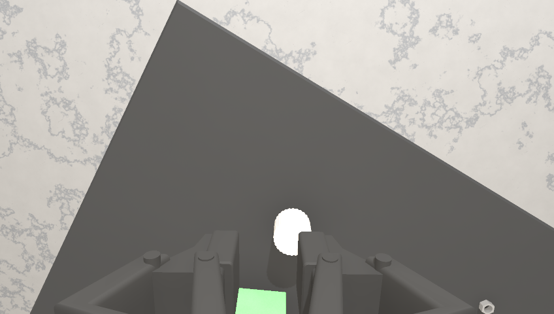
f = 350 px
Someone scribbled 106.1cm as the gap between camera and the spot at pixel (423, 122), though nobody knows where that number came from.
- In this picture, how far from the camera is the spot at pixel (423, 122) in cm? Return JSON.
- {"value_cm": 112.5}
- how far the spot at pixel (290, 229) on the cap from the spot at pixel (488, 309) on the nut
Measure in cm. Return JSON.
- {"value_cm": 18.6}
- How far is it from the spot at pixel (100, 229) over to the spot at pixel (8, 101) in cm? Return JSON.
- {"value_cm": 115.3}
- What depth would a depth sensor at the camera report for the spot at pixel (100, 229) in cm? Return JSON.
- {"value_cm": 28.4}
